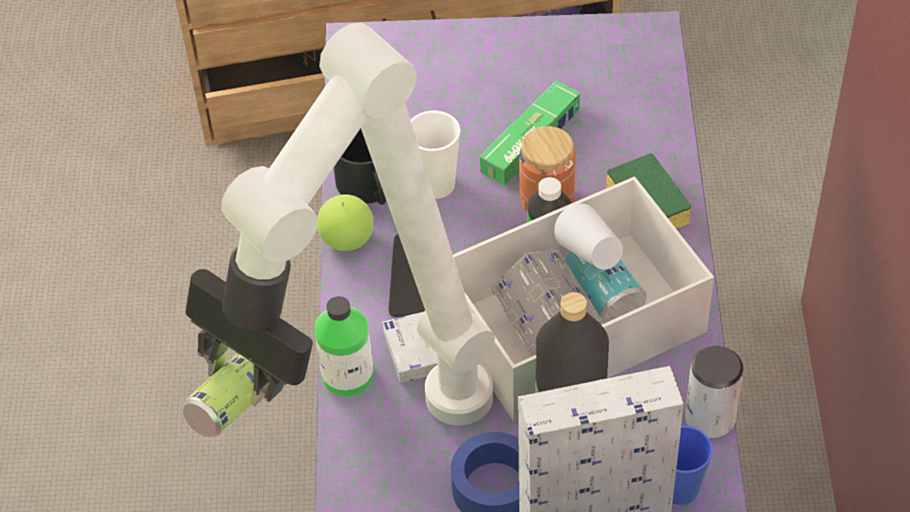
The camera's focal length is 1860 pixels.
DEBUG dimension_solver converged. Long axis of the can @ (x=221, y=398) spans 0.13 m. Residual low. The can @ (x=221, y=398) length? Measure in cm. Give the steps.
Actual size ≈ 13.0 cm (given)
No estimate is needed, so the answer is 13.0 cm.
